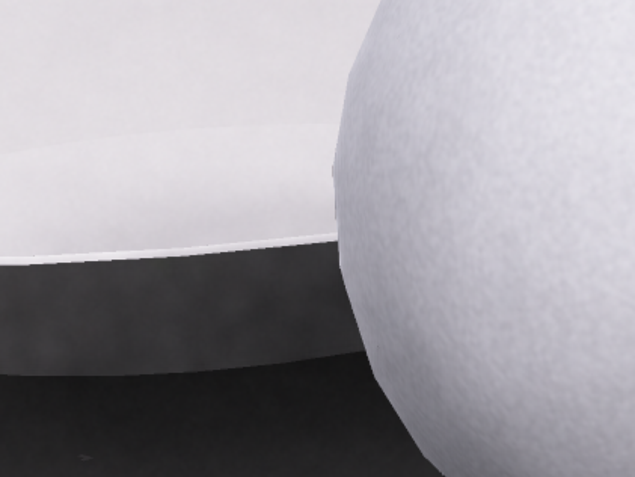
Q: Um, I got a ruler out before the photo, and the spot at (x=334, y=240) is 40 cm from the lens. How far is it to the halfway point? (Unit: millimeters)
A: That comes to 200 millimetres.
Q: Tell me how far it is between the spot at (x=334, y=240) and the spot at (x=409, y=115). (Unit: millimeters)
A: Straight line: 79 millimetres.
